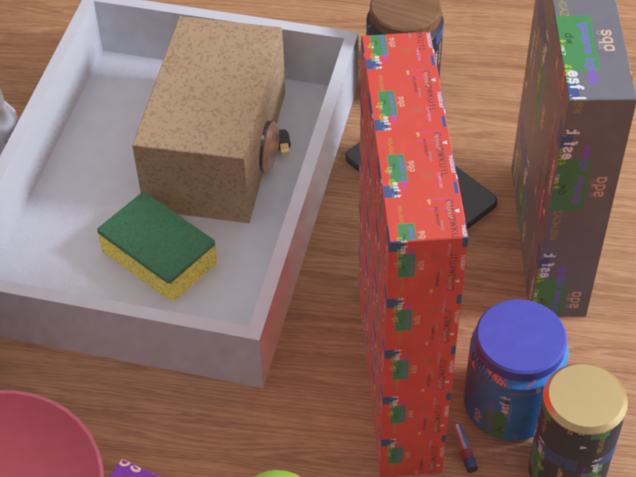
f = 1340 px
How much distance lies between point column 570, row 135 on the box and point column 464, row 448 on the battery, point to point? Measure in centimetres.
28.8 cm
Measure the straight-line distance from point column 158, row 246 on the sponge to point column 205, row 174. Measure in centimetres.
8.3 cm
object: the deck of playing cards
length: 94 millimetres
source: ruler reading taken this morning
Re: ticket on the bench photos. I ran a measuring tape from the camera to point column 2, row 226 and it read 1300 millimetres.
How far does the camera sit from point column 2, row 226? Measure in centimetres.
130 cm
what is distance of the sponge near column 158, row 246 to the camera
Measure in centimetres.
127 cm
